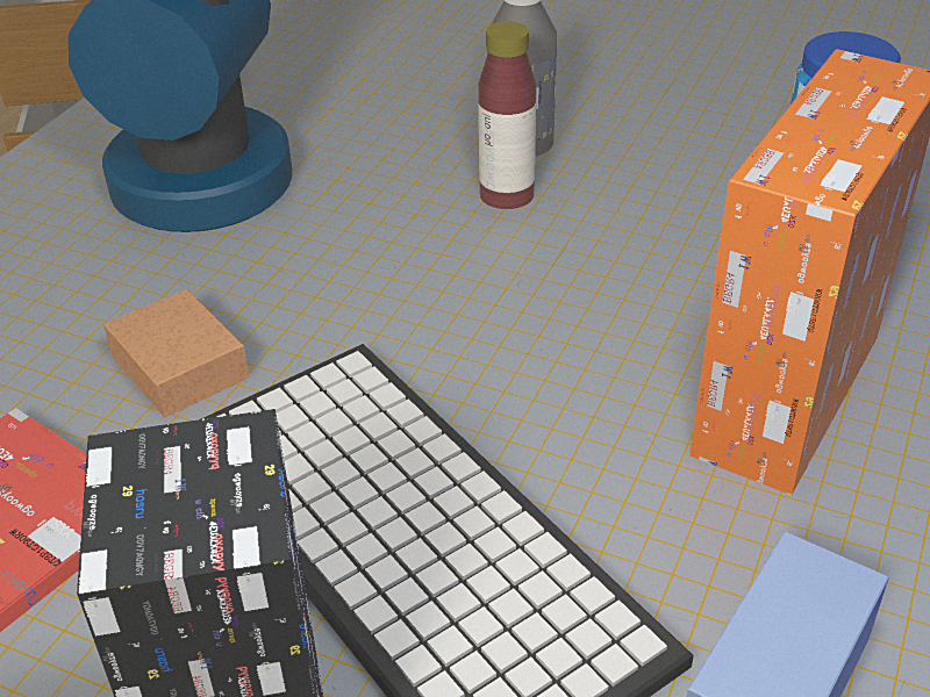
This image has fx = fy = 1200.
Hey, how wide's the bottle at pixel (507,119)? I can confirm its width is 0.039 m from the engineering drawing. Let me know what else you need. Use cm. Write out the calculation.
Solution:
Physical size = 3.9 cm (as stated)
There's nothing to calculate: the width is 3.9 cm.
